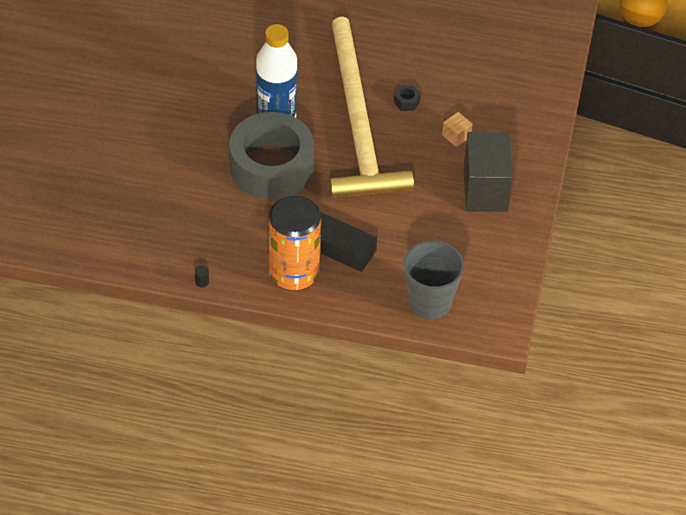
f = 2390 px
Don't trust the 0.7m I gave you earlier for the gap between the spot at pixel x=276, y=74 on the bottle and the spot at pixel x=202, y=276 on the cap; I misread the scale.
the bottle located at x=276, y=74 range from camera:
3.2m.
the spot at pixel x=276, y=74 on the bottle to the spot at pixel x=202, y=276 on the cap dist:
0.3m.
